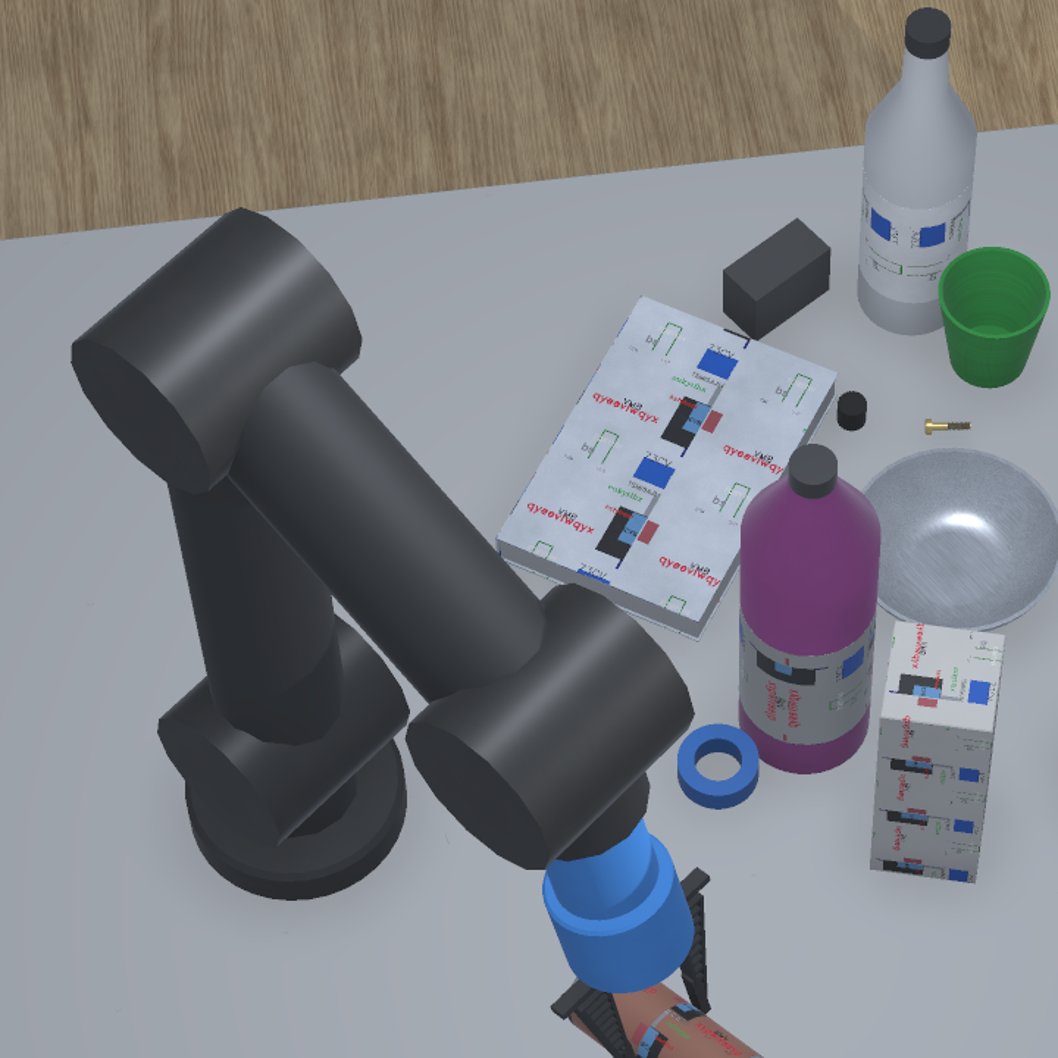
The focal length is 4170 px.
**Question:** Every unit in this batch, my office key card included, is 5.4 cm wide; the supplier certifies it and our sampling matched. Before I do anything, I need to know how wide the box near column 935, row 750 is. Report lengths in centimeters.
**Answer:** Around 7 cm.

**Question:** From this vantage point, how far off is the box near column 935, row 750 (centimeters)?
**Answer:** Around 259 cm.

